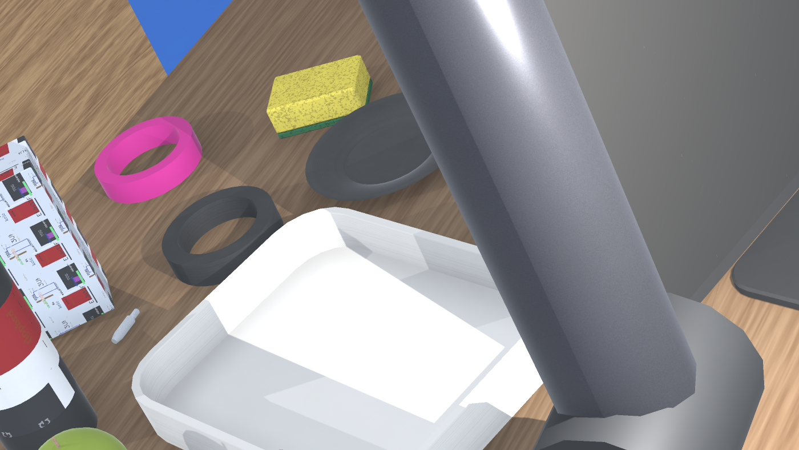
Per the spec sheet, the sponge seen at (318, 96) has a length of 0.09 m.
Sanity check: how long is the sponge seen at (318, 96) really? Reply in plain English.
The true length of the sponge seen at (318, 96), not its pixel size, is 0.09 m.
